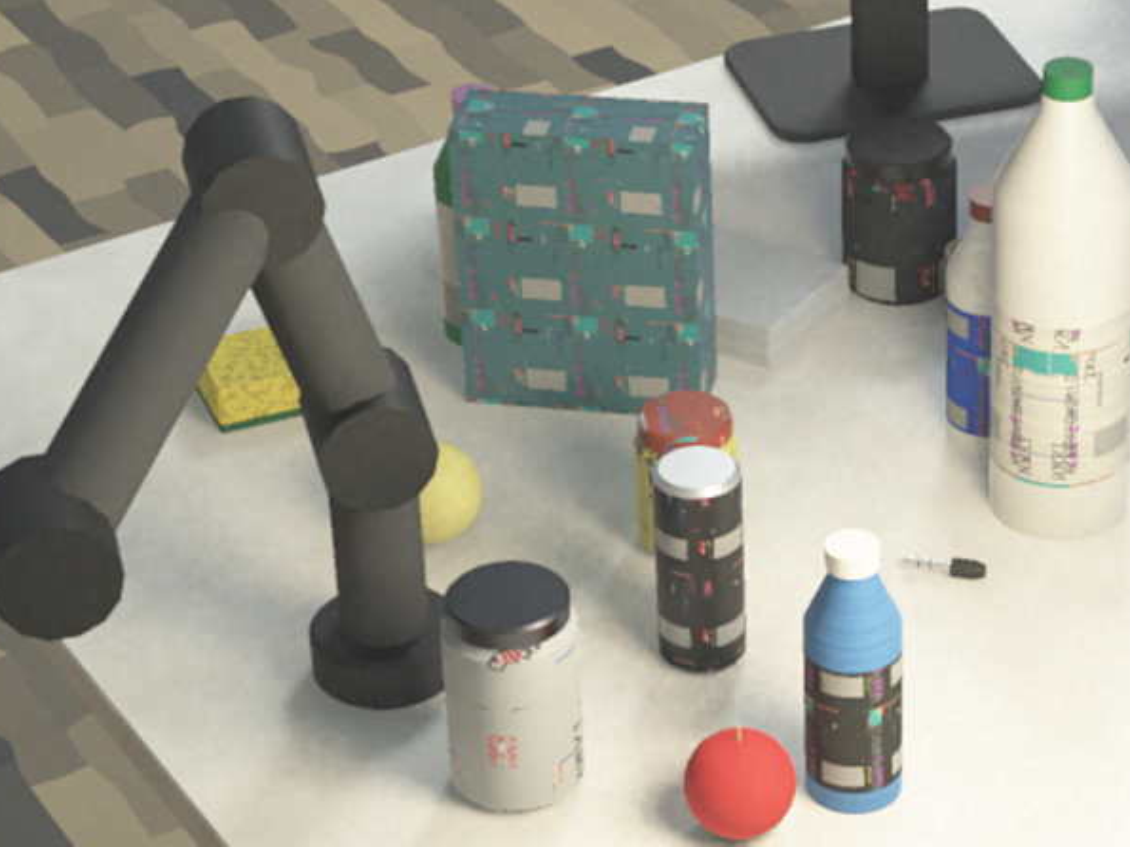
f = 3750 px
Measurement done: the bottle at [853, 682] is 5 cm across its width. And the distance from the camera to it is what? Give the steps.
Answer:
Actual size = 5.0 cm (given)
Edges: (804, 672), (901, 672)
Size in the image = 901 - 804 = 97 px
Distance from the camera = focal length * actual size / size in the image = 3750 * 5.0 / 97 = 193.3 cm
